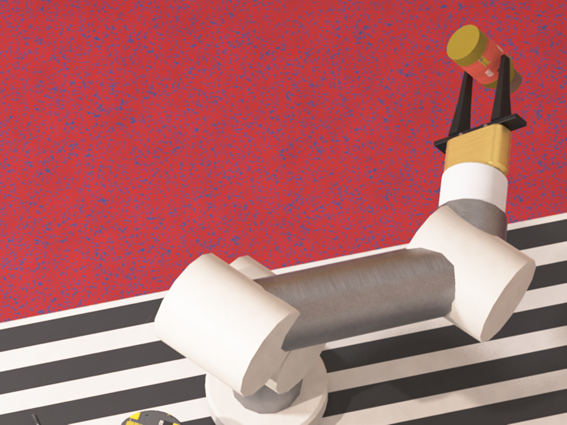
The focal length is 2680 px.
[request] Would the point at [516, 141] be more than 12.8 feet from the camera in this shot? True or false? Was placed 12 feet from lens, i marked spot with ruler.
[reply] False
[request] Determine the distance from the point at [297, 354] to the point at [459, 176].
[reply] ~0.8 feet
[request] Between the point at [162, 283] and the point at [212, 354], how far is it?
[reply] ~3.9 feet
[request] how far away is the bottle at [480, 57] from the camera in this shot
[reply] ~8.6 feet
